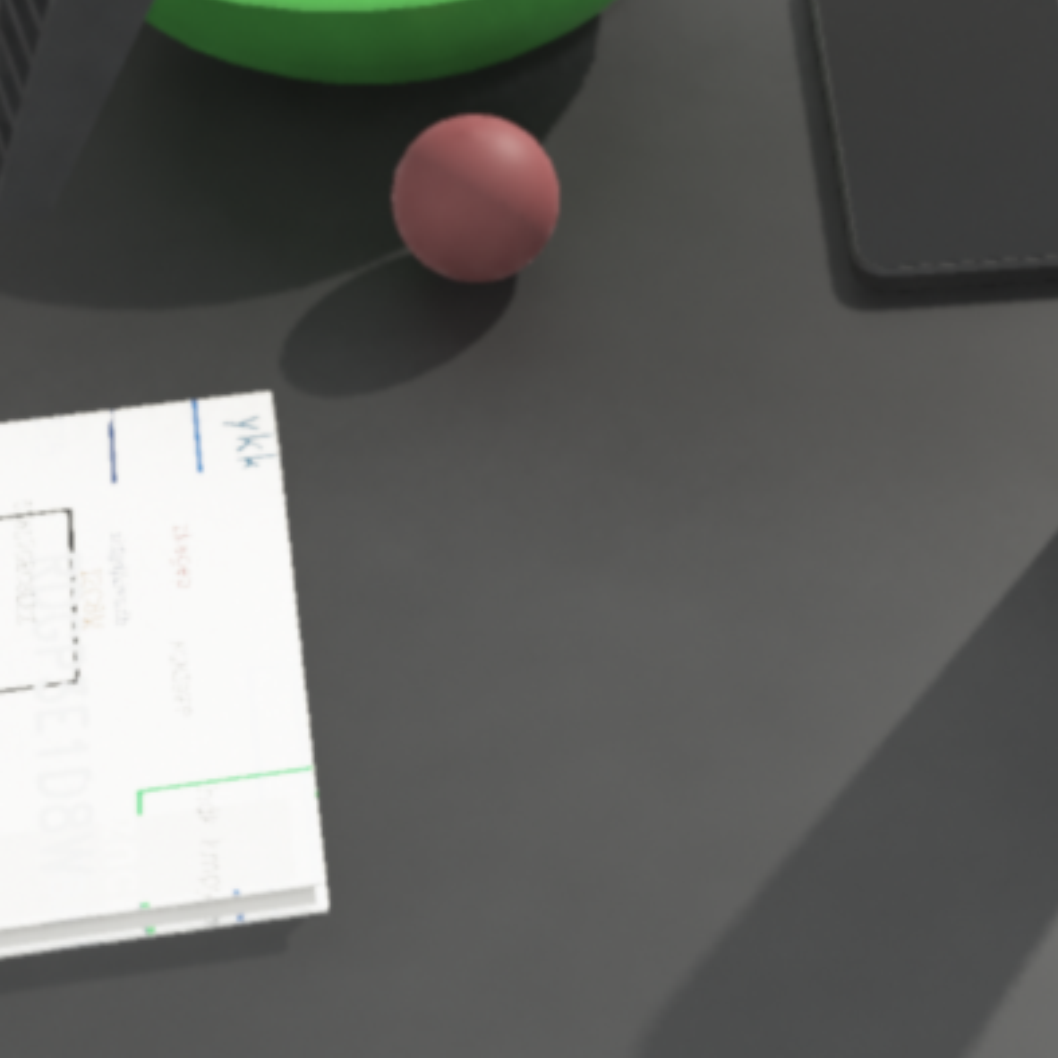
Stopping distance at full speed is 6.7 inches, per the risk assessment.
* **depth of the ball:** 35.5 inches
